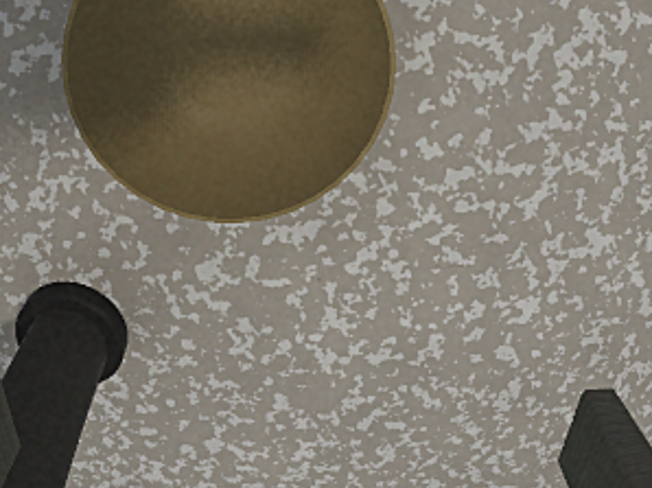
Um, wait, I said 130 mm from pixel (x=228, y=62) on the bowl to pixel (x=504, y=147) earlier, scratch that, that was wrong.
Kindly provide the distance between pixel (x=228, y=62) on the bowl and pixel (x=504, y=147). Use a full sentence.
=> A straight line from pixel (x=228, y=62) on the bowl to pixel (x=504, y=147) would be 192 mm long.
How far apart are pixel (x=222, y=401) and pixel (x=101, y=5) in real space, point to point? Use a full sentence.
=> Taking depth into account, pixel (x=222, y=401) and pixel (x=101, y=5) are 329 mm apart.
